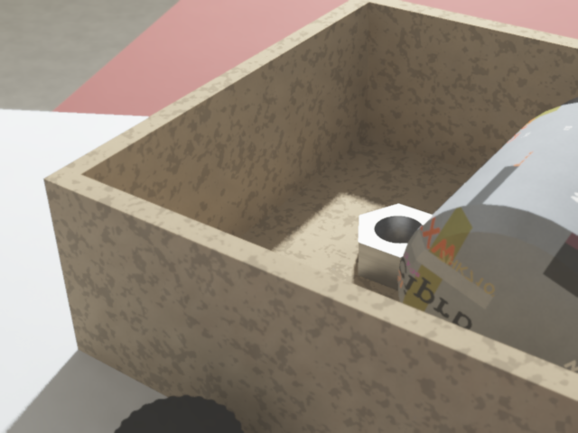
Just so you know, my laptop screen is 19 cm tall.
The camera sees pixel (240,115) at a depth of 38 cm.
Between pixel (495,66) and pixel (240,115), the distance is 12 cm.
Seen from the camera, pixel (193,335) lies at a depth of 30 cm.
